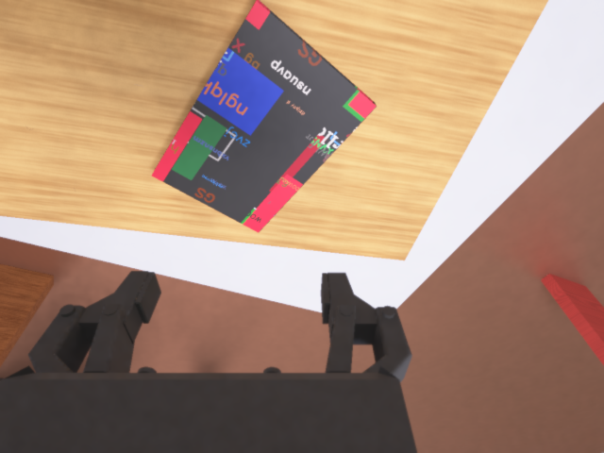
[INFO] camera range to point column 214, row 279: 44.4 cm
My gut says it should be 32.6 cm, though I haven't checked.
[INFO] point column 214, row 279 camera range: 44.4 cm
